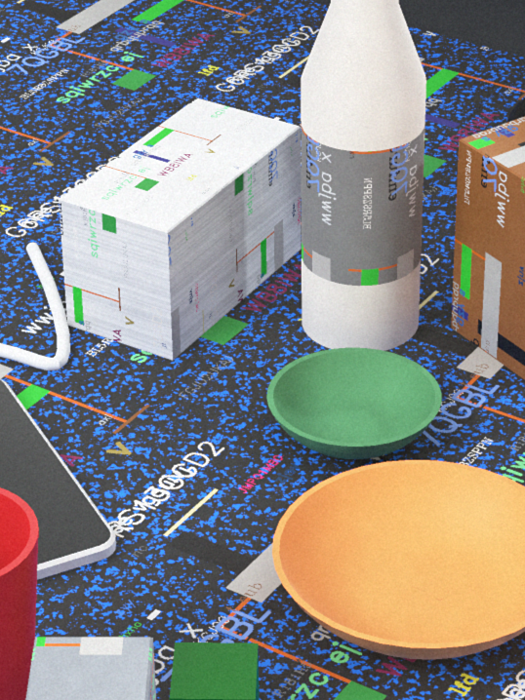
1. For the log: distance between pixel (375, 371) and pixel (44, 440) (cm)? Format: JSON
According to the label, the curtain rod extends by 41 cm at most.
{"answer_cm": 16.5}
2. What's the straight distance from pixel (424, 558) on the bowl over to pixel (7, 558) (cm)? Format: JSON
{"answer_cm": 20.7}
